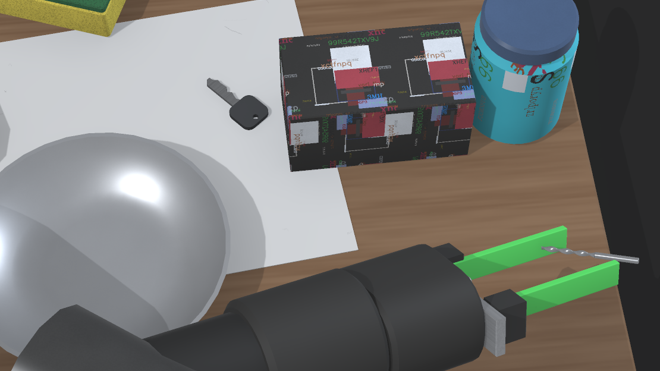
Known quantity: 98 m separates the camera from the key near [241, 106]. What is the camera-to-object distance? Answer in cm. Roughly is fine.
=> I think there's been a mix-up: it looks like 98 centimetres, not 98 m.
